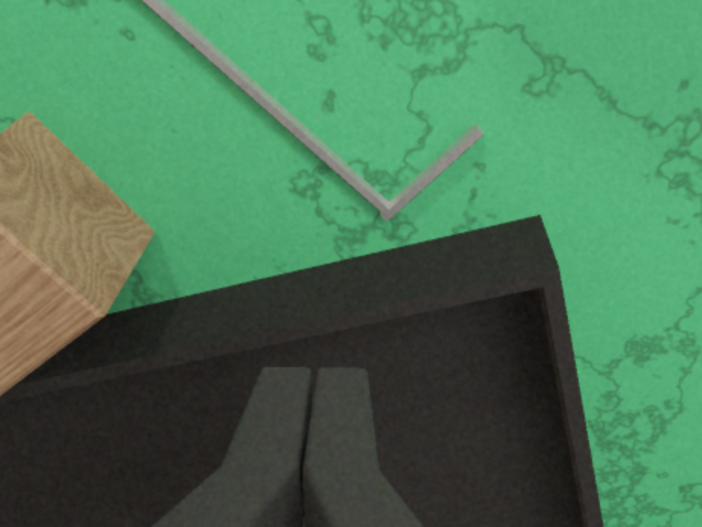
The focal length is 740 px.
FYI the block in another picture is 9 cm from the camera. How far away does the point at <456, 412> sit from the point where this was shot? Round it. 20 cm
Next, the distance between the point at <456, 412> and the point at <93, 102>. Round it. 12 cm
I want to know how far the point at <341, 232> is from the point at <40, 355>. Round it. 7 cm
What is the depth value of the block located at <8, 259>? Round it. 14 cm
